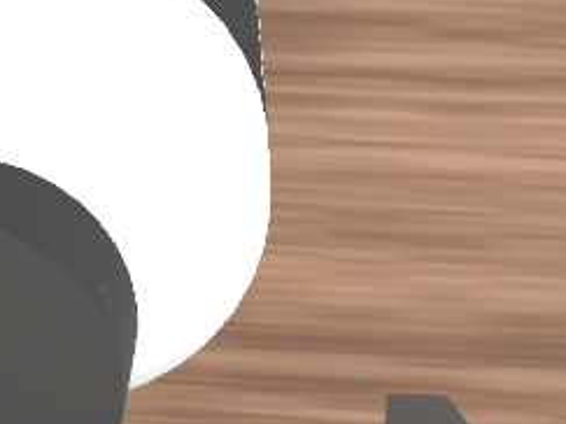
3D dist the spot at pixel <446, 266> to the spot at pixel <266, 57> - 59 mm.
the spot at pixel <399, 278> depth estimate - 241 mm.
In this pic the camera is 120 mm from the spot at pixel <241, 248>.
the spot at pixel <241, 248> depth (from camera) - 120 mm.
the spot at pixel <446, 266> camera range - 235 mm.
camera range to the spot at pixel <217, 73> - 116 mm.
